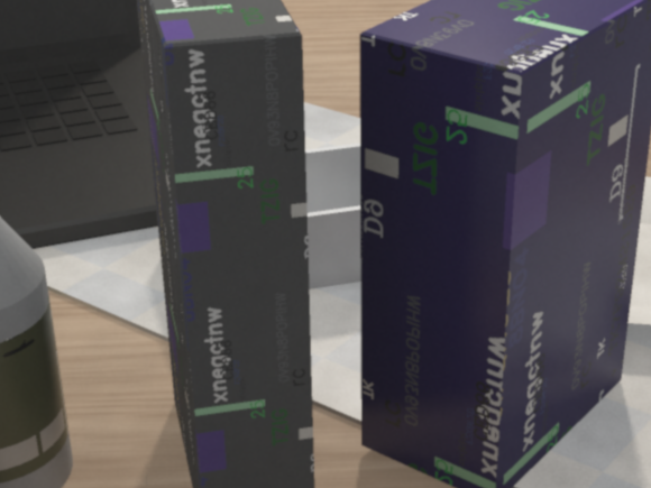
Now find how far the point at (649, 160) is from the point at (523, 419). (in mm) approx 295 mm
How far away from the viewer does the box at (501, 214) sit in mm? It's 410 mm away.
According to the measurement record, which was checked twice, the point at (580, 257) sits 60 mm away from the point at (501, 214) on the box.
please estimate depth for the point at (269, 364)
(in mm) That's 402 mm.
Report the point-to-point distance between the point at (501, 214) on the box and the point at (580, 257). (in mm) It comes to 60 mm.
